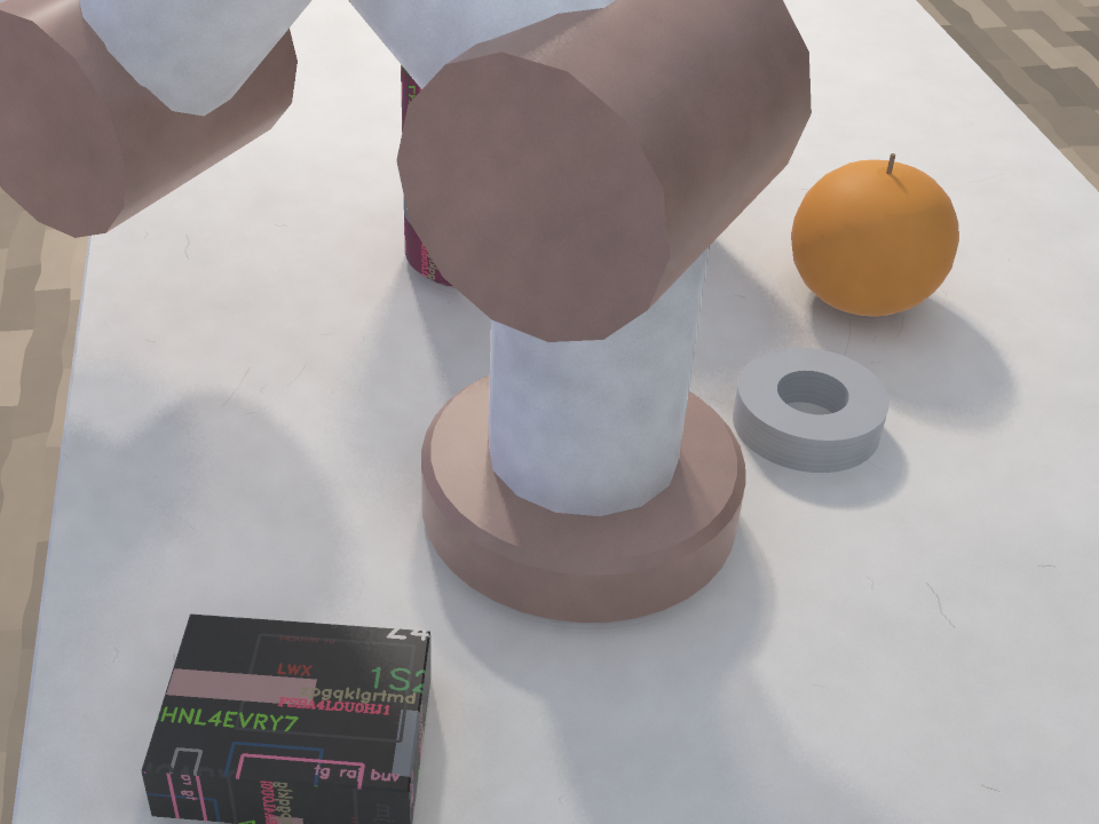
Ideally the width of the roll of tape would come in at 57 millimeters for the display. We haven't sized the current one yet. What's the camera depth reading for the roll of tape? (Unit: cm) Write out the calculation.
Real size ≈ 6.5 cm
Edge pixels: (736, 393), (883, 426)
Size in the image = sqrt((883 - 736)^2 + (426 - 393)^2) = 151 px
Focal length ≈ 1380 px
Distance = focal length * real size / size in the image = 1380 * 6.5 / 151 = 59.4 cm
